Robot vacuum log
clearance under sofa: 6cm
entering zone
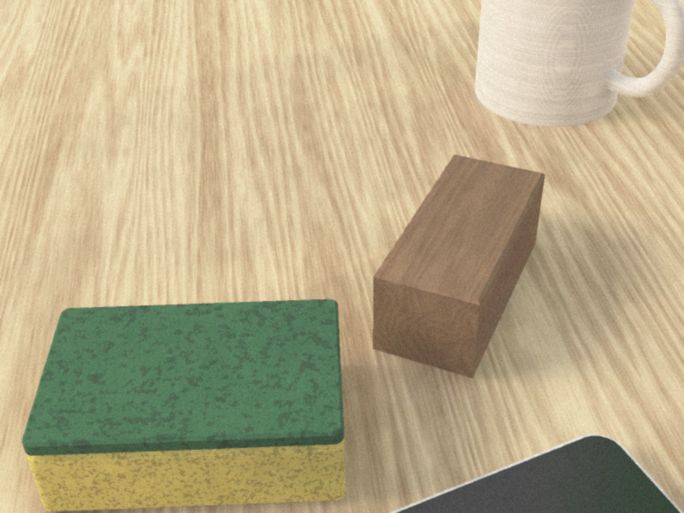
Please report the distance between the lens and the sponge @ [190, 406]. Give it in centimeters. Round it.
29
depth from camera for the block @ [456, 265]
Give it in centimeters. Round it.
34
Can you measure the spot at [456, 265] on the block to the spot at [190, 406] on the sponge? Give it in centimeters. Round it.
11
